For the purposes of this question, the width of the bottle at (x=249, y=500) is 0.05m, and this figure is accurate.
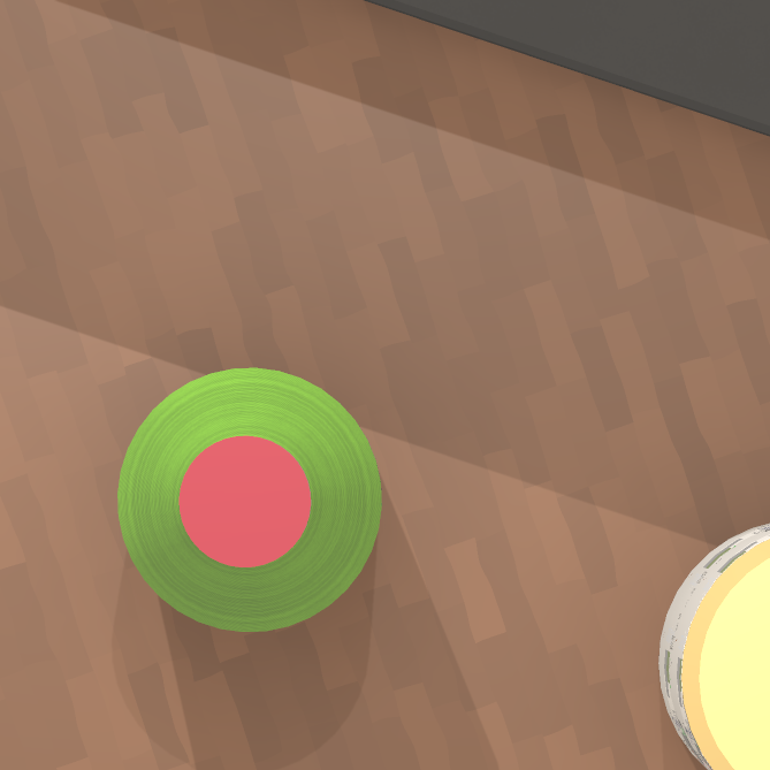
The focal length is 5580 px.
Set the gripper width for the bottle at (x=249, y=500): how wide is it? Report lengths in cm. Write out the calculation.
Actual size = 5.0 cm (your figure)
So the width is 5.0 cm.
